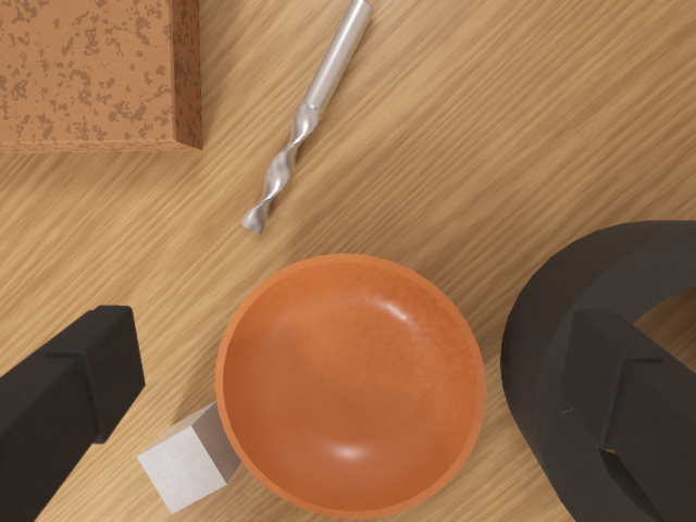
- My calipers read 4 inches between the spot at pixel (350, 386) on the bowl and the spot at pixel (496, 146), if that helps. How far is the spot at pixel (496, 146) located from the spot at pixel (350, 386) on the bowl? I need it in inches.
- 4 inches
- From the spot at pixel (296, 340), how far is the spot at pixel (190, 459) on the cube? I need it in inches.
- 2.1 inches
